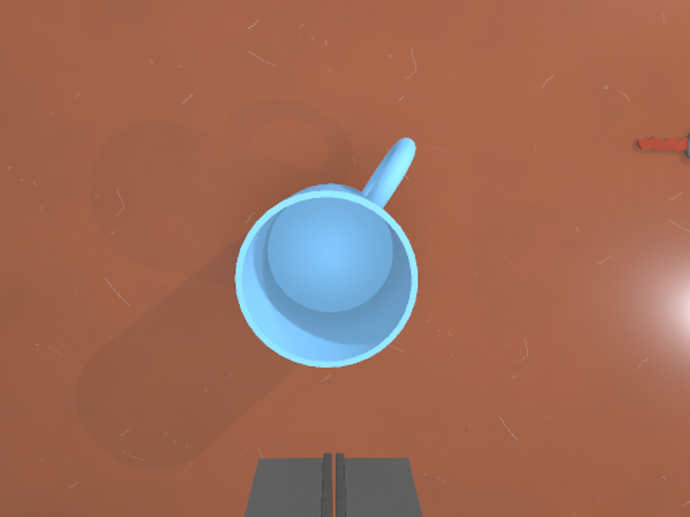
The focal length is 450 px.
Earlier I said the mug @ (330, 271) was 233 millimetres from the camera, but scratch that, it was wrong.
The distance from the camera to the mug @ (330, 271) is 289 millimetres.
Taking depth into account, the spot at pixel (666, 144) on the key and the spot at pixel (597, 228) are 63 millimetres apart.
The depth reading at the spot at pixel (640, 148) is 279 millimetres.
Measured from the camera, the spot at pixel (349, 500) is 82 millimetres away.
